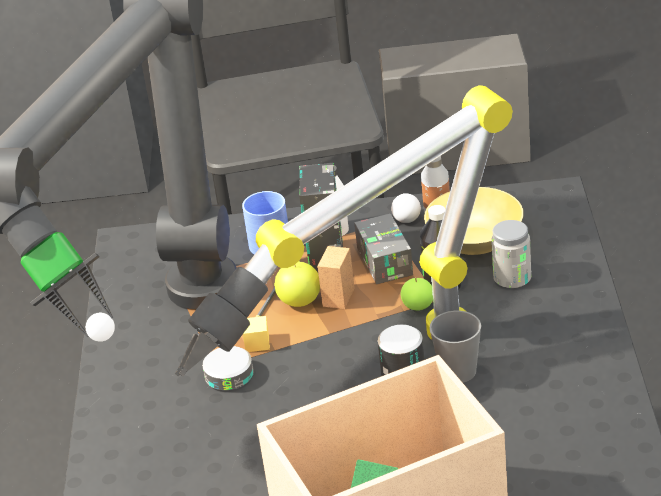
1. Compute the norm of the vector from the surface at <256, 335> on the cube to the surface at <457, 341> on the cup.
roughly 0.38 metres
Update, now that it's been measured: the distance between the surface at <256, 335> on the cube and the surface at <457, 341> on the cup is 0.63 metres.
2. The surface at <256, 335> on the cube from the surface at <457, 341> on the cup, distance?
0.63 metres
